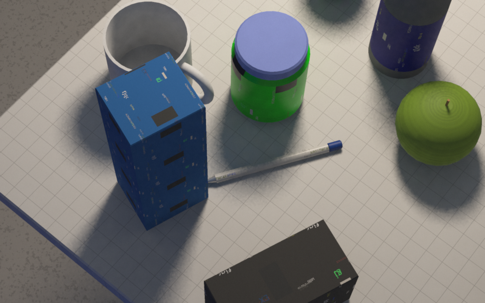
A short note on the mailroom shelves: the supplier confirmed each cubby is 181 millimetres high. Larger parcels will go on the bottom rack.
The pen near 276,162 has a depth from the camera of 990 millimetres.
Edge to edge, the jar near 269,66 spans 74 millimetres.
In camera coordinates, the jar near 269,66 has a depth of 928 millimetres.
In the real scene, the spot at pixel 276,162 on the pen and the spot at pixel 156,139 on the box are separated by 214 millimetres, point to point.
